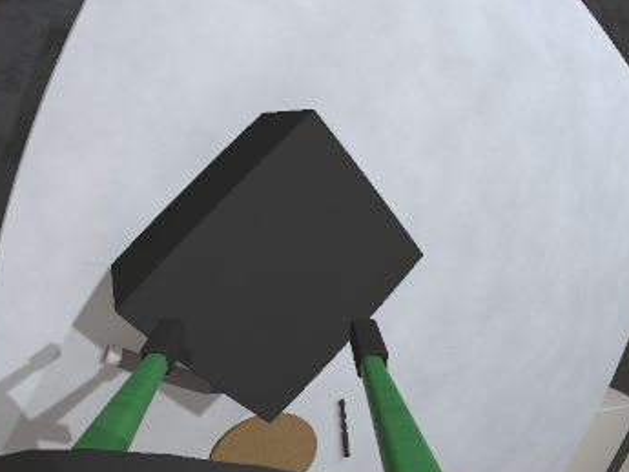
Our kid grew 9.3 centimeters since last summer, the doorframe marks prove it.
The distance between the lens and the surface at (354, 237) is 24.8 centimeters.
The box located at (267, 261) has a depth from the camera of 22.7 centimeters.
